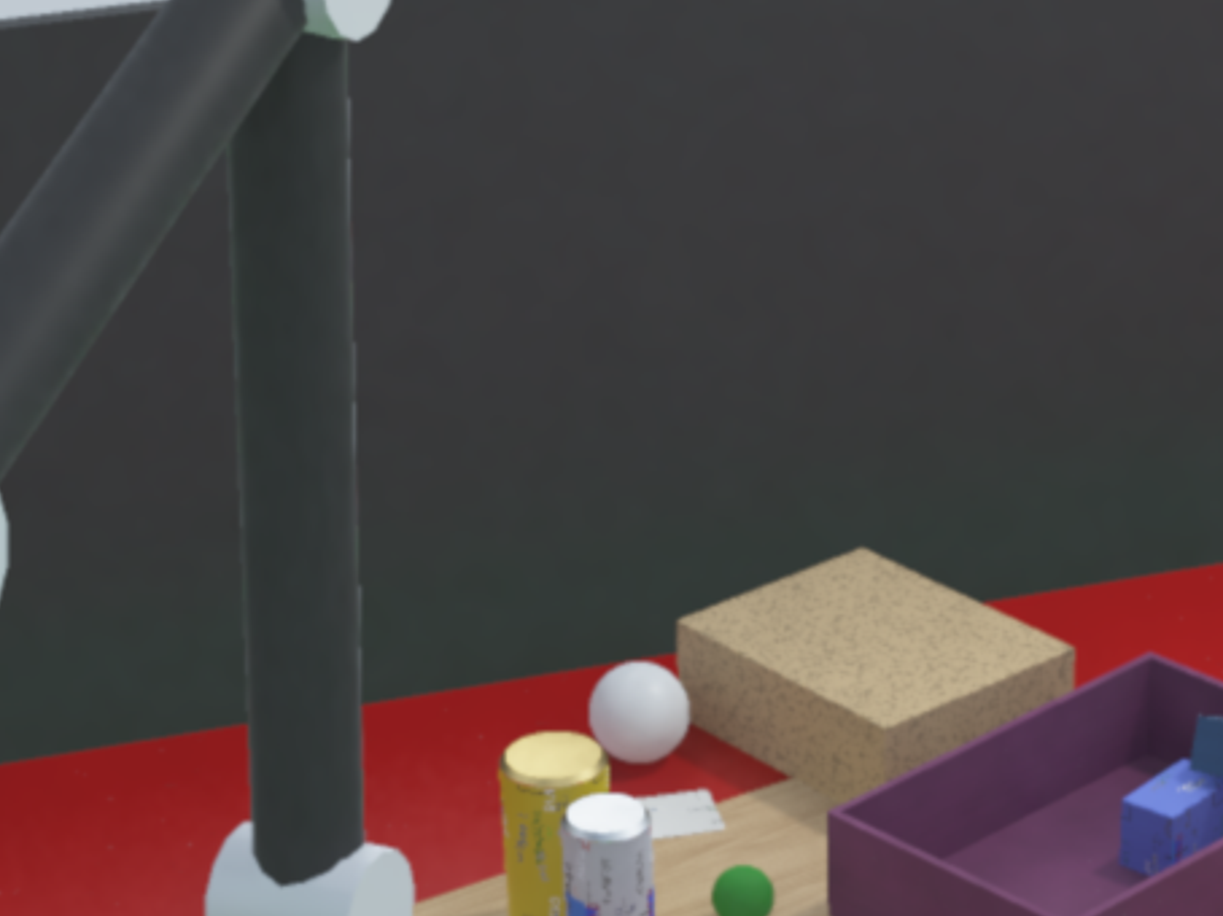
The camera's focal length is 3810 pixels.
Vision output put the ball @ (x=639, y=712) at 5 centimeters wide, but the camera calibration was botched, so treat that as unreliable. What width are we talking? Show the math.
Depth ≈ 252.8 cm
Opposite edges: (591, 712), (688, 712)
Span in the image = 688 − 591 = 97 px
True span = depth × span in the image ÷ focal length = 252.8 × 97 ÷ 3810 = 6.4 cm
